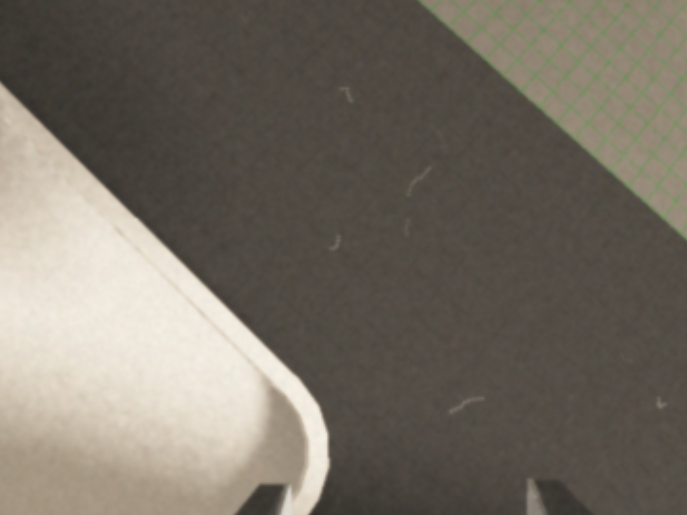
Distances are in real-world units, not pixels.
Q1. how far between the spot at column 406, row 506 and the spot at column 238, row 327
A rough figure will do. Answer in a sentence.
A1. It's about 0.06 meters.

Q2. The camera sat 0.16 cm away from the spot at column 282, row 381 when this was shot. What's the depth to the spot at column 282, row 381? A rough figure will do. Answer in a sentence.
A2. Roughly 0.16 meters. The 0.16 cm figure must have the wrong number or unit.

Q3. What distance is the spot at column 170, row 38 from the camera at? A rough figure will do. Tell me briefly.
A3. Close to 0.19 meters.

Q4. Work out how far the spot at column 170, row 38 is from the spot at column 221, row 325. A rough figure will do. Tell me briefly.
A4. Around 0.08 meters.

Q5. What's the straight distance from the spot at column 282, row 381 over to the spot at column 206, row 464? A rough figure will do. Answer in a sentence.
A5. It's about 0.03 meters.

